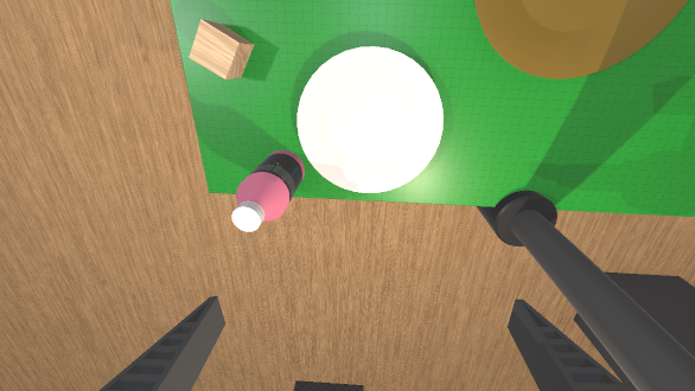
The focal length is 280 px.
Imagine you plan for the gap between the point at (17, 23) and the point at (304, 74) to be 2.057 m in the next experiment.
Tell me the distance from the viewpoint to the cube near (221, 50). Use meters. The camera is separated from the cube near (221, 50) by 0.321 m.
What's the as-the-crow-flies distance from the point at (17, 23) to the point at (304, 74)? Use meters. The 3D distance between the point at (17, 23) and the point at (304, 74) comes to 1.484 m.
